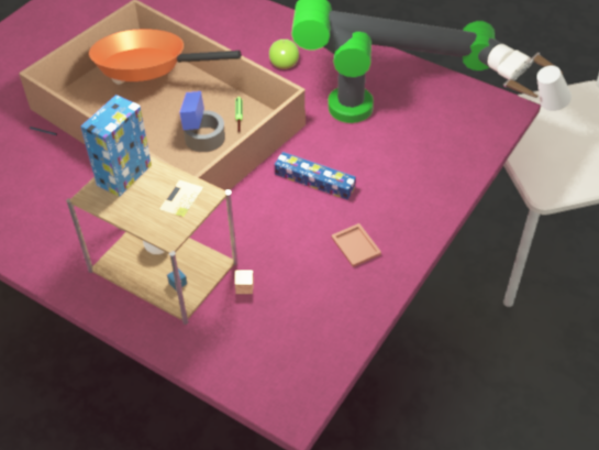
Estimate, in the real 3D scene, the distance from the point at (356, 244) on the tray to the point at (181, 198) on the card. Roughly 44 centimeters
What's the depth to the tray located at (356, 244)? Roughly 199 centimeters
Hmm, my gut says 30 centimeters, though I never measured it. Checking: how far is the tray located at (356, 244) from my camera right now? Roughly 199 centimeters
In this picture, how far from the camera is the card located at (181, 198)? Roughly 178 centimeters
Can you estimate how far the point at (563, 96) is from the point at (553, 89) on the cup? Roughly 4 centimeters
